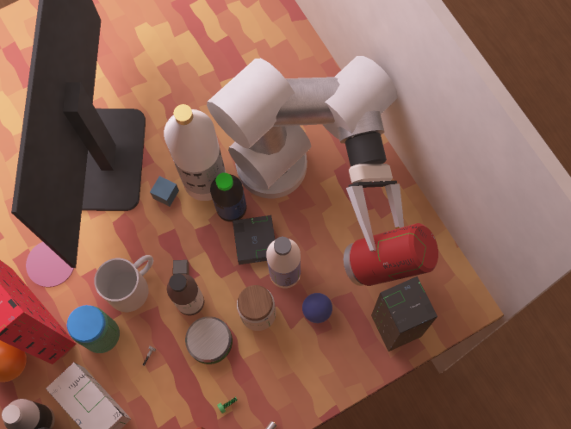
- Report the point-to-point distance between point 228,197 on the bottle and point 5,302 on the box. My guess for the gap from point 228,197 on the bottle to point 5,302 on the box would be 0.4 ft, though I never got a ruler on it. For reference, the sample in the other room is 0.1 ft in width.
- 1.4 ft
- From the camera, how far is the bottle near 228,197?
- 4.9 ft
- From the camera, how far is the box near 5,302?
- 4.1 ft
